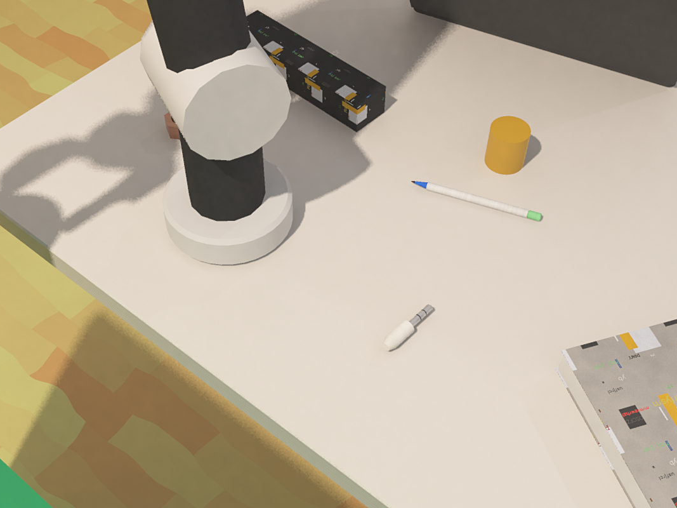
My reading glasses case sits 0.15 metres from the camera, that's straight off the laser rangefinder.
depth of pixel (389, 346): 0.775 metres
